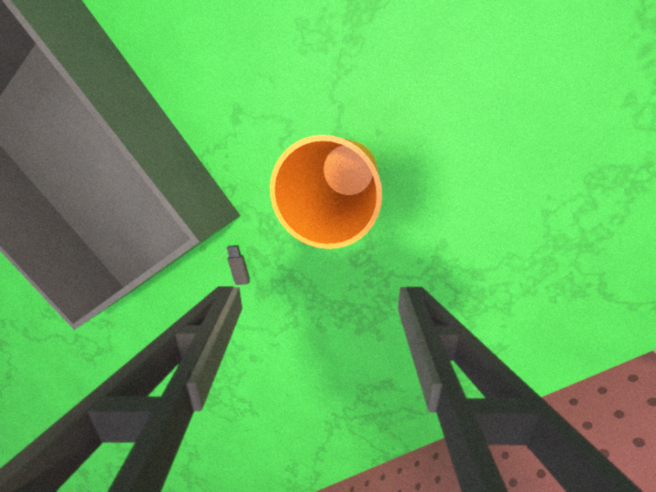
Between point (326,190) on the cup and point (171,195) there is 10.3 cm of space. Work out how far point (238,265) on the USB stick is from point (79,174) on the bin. ~16 cm.
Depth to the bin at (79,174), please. ~28.7 cm.
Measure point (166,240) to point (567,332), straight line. ~33.4 cm.
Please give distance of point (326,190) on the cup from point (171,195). 10.3 cm.
